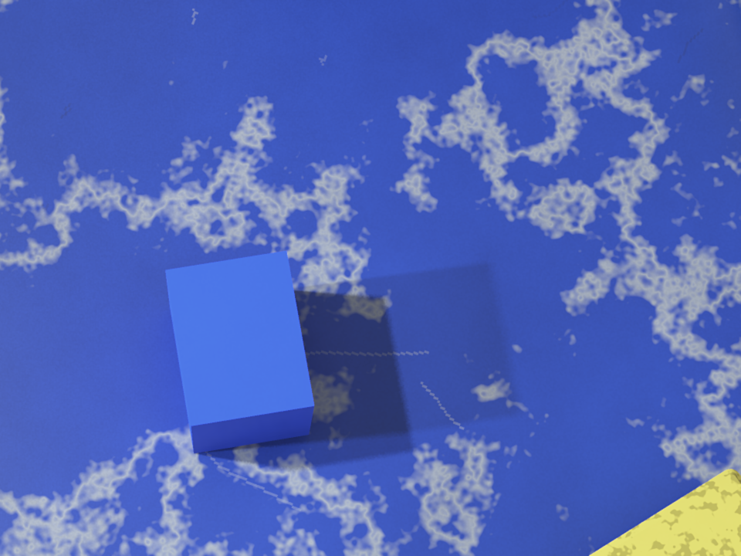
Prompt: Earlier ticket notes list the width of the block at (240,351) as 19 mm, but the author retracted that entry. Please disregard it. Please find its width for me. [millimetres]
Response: 35 mm

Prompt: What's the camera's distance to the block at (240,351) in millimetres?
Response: 585 mm

